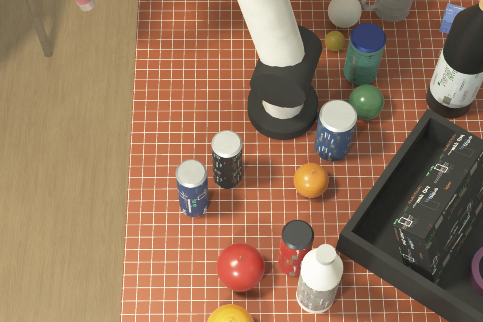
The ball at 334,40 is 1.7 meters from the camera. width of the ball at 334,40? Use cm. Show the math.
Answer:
Distance = 170.0 cm (as stated)
Edge pixels: (327, 34), (341, 47)
Span in the image = √((341 - 327)² + (47 - 34)²) = 19 px
Focal length ≈ 870 px
True span = distance × span in the image / focal length = 170.0 × 19 / 870 = 3.7 cm
